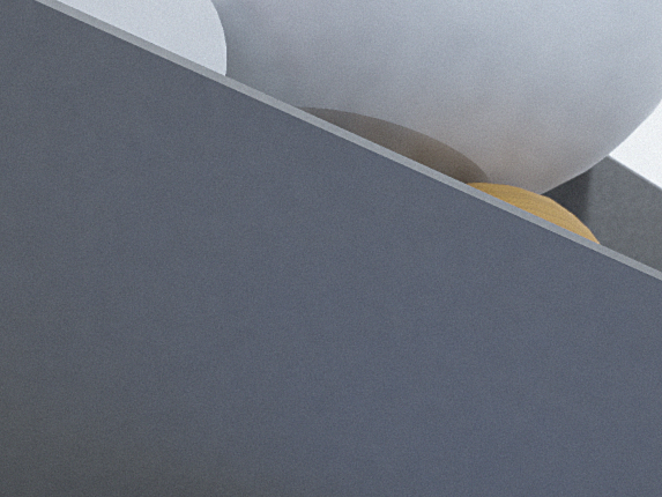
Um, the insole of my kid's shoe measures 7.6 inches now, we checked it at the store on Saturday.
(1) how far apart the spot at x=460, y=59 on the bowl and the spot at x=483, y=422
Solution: 4.1 inches.
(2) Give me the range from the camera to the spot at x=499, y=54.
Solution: 11.5 inches.
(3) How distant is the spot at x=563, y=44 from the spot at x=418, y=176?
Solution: 4.4 inches.
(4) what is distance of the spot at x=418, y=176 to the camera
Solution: 7.6 inches.
